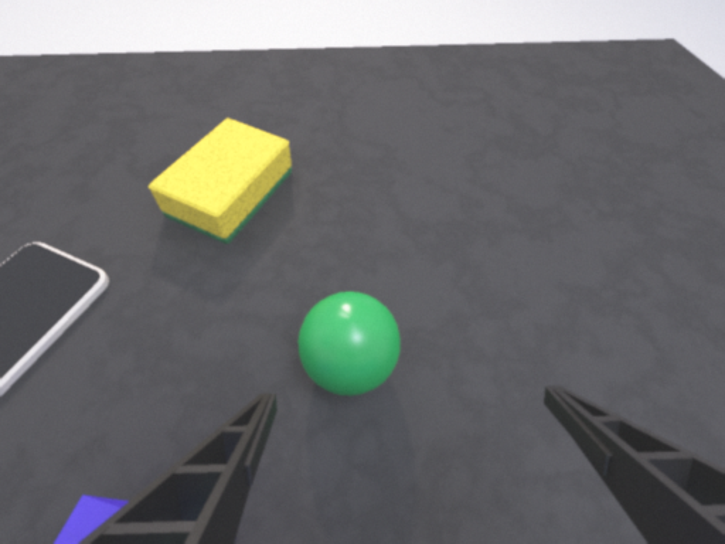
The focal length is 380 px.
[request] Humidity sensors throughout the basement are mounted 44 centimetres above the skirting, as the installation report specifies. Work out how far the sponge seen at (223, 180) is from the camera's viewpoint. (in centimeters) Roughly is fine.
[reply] 27 centimetres.
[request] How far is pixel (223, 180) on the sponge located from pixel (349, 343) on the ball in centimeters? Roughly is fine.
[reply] 16 centimetres.
